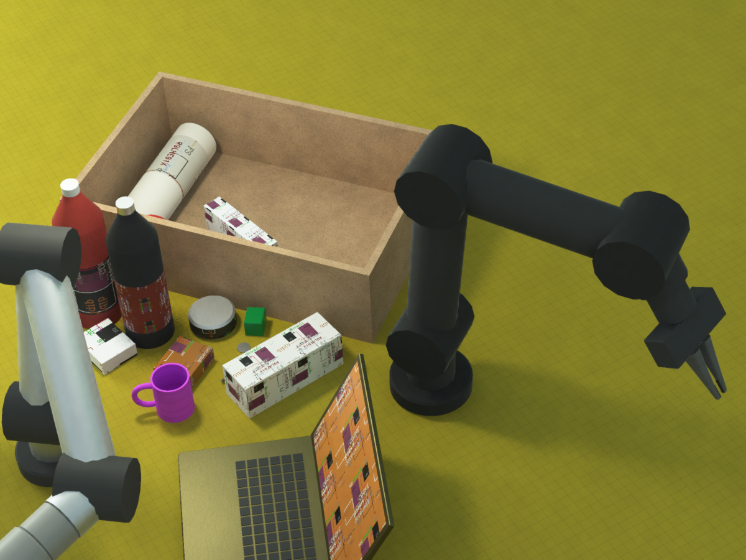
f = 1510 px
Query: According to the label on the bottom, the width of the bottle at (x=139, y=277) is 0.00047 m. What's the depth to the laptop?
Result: 2.44 m
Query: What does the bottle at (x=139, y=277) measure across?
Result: Roughly 0.09 m. The 0.00047 m figure must have the wrong number or unit.
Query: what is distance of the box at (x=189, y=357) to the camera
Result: 2.63 m
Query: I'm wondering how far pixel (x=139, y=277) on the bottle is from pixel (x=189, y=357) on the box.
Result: 0.17 m
